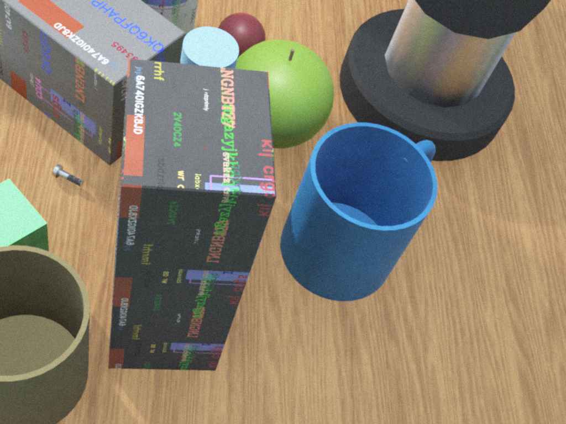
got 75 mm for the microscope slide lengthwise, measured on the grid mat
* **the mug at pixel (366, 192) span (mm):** 124
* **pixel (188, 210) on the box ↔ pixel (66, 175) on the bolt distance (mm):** 237
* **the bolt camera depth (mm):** 579
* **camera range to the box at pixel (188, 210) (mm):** 370
